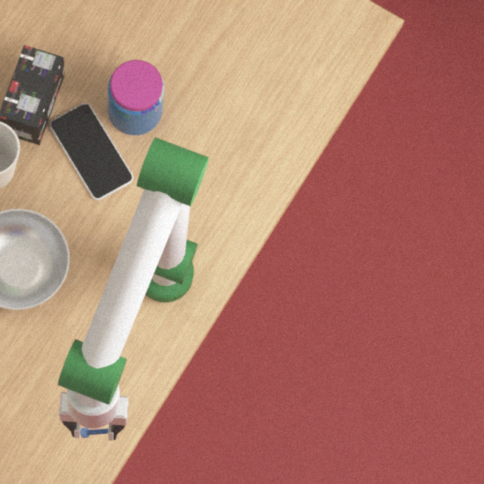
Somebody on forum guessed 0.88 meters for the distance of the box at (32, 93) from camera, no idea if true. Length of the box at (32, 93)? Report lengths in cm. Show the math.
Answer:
Depth ≈ 307.6 cm
Endpoints: (17, 135), (46, 52)
Apparent size = √((46 − 17)² + (135 − 52)²) = 88 px
Focal length ≈ 1990 px
Physical size = depth × apparent size / focal length = 307.6 × 88 / 1990 = 13.6 cm
